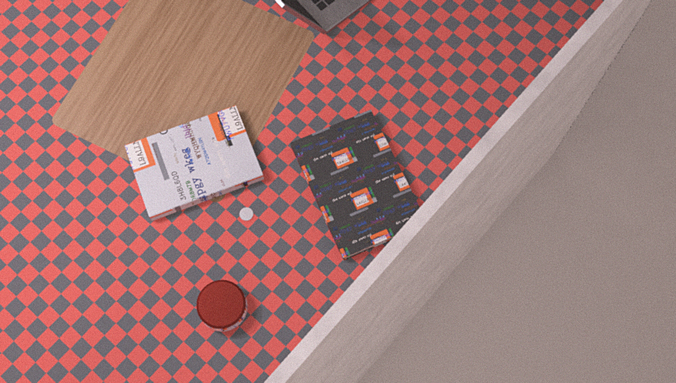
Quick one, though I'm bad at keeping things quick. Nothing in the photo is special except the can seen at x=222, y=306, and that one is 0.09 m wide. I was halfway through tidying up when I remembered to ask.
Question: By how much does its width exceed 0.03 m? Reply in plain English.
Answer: It works out to 0.06 m.

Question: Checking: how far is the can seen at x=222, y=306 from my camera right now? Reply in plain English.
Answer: Depth: 1.56 m.

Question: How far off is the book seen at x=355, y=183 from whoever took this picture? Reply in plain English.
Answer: 1.65 m from the camera.

